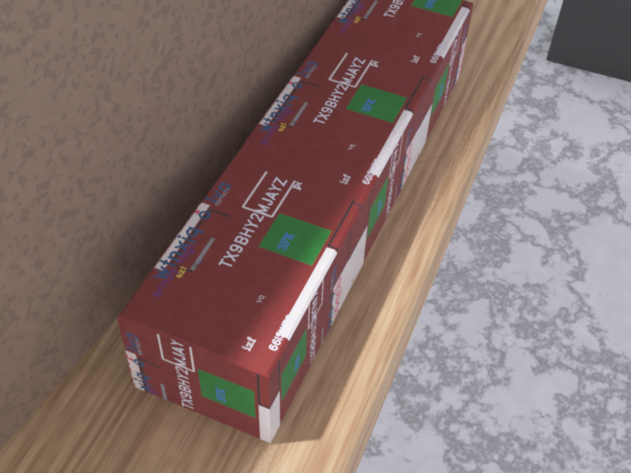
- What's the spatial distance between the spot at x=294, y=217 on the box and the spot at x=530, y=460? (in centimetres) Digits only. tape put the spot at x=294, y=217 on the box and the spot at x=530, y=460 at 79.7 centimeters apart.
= 79.7
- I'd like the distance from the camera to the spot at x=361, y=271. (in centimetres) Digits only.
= 24
